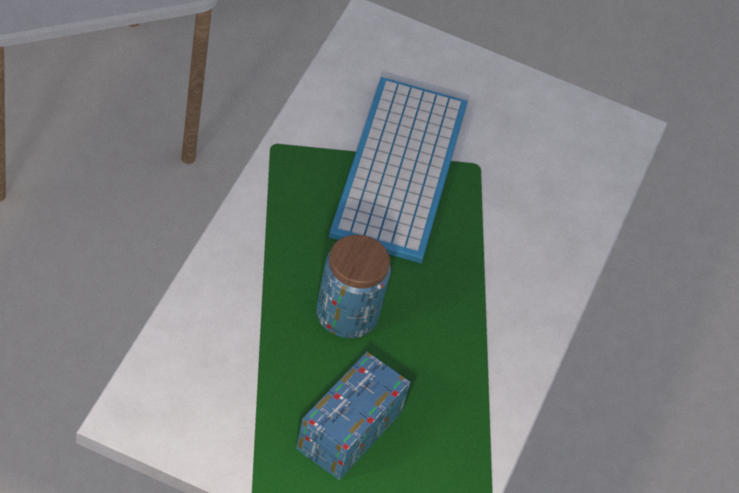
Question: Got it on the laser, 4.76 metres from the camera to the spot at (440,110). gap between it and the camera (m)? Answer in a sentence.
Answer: That's 4.76 metres.

